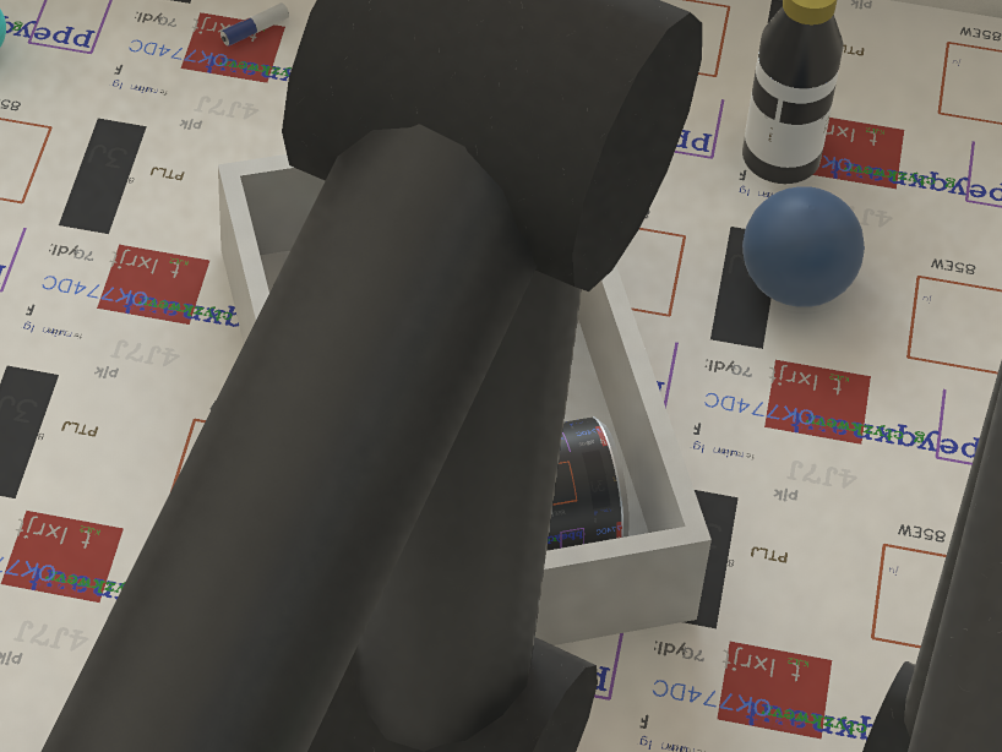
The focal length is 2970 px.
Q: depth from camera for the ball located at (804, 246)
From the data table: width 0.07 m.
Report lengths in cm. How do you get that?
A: True size ≈ 7.0 cm (given)
Edge pixels: (760, 289), (845, 204)
Apparent size = √((845 - 760)² + (289 - 204)²) = 120 px
Depth = focal length × true size / apparent size = 2970 × 7.0 / 120 = 173.2 cm
